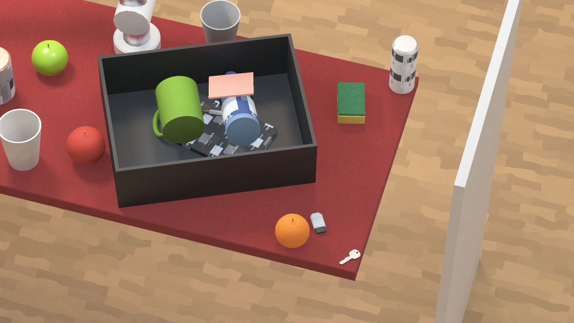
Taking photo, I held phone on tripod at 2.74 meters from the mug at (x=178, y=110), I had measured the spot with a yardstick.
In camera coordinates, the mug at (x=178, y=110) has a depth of 2.74 meters.
